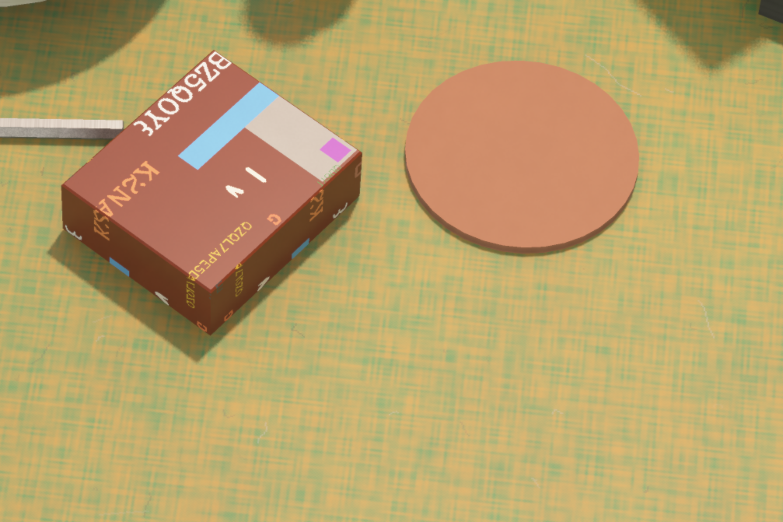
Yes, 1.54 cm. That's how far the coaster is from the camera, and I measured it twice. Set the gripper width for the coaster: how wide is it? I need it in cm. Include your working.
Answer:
1.54 cm can't be right, so I'll go by the picture.
Distance from the camera ≈ 153.8 cm
Opposite edges: (406, 145), (637, 168)
Apparent size = √((637 − 406)² + (168 − 145)²) = 232 px
Focal length ≈ 4000 px
Actual size = distance from the camera × apparent size ÷ focal length = 153.8 × 232 ÷ 4000 = 8.9 cm
